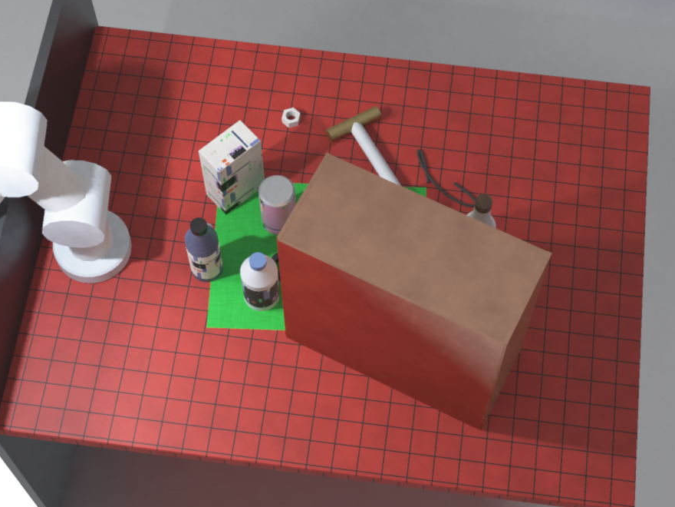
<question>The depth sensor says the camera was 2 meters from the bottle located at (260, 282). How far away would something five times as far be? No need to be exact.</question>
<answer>10 meters</answer>
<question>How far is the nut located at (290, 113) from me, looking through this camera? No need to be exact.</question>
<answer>roughly 2.2 meters</answer>
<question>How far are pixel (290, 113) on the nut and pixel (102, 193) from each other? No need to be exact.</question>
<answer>roughly 0.4 meters</answer>
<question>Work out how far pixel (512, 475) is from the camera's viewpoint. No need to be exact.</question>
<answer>roughly 2 meters</answer>
